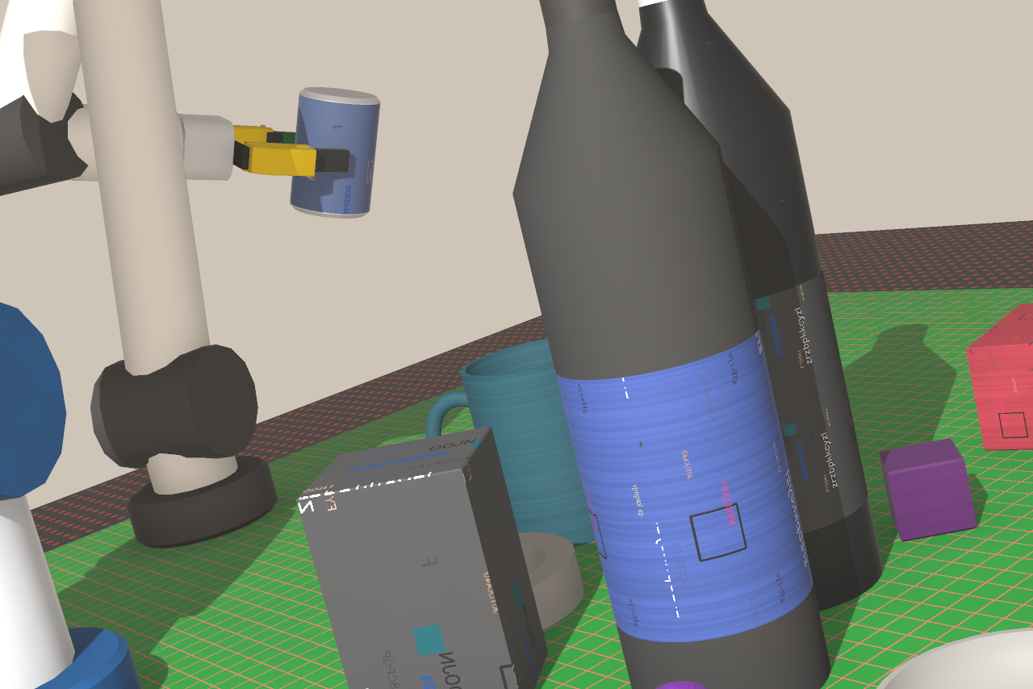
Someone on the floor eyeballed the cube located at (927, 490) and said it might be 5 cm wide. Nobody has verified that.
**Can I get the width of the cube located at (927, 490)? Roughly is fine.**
Around 4 cm across.

